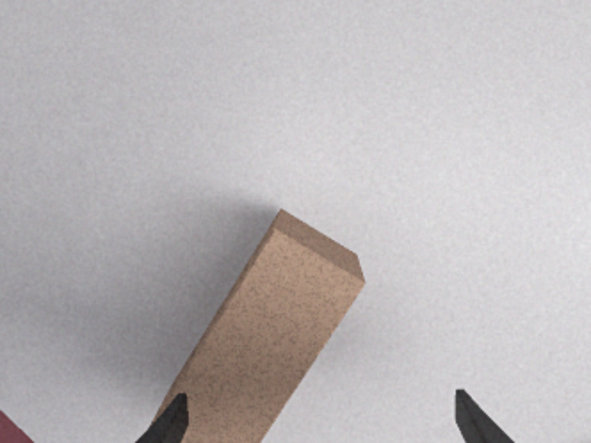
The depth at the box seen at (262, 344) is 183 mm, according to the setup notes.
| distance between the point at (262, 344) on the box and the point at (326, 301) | 27 mm |
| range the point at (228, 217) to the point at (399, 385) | 102 mm |
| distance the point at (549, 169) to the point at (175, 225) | 152 mm |
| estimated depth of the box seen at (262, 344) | 183 mm |
